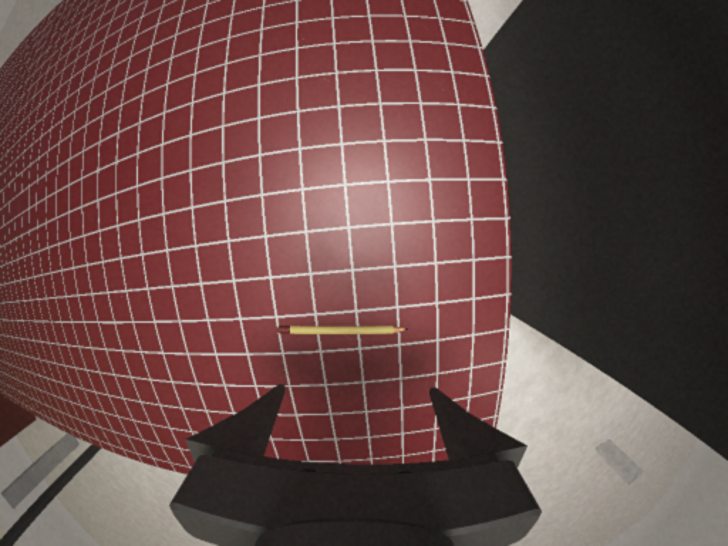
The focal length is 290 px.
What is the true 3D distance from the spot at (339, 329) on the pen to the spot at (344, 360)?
Around 3.4 cm.

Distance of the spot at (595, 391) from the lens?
Around 104.6 cm.

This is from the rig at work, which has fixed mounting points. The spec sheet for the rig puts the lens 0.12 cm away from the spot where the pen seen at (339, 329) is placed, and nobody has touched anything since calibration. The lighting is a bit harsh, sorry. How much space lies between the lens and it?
Roughly 24.1 cm. The 0.12 cm figure must have the wrong number or unit.

